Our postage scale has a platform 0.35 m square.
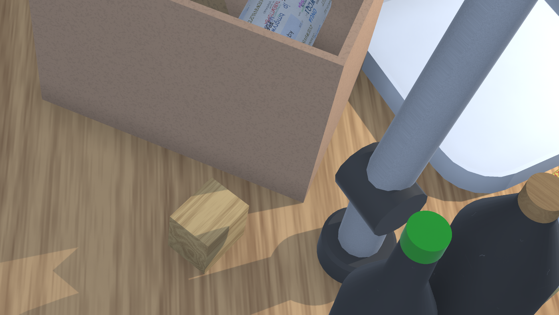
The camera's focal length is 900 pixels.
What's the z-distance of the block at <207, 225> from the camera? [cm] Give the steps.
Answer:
Real size ≈ 8.0 cm
Endpoints: (179, 253), (235, 195)
Size in the image = √((235 − 179)² + (253 − 195)²) = 81 px
Distance = focal length × real size / size in the image = 900 × 8.0 / 81 = 88.9 cm
